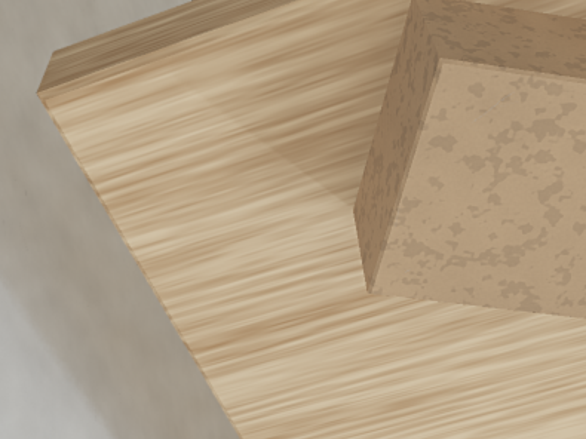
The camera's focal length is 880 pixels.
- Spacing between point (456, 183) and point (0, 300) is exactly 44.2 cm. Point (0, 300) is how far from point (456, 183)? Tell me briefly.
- It comes to 44.2 cm.
